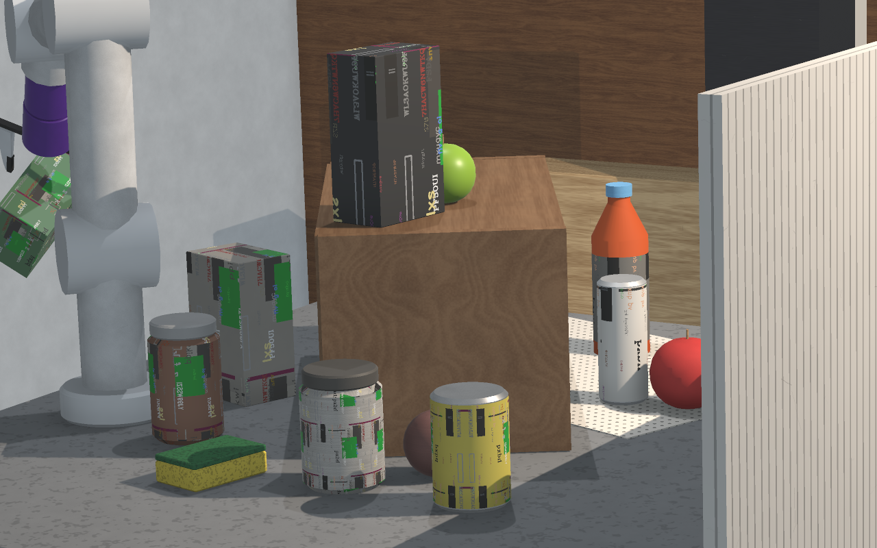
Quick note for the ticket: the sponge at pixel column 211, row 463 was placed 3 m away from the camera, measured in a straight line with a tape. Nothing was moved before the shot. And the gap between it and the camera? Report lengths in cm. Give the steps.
Distance = 300.0 cm (as stated)
Answer: 300.0 cm
